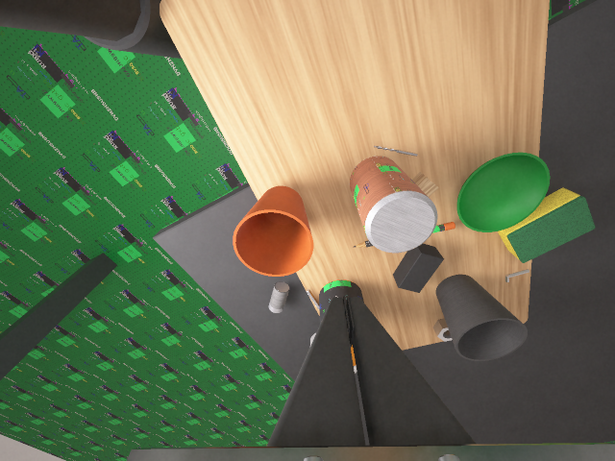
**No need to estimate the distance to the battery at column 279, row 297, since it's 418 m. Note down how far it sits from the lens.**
418 m can't be right. It looks like about 418 millimetres.

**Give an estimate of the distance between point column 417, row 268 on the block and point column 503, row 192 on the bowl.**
About 149 millimetres

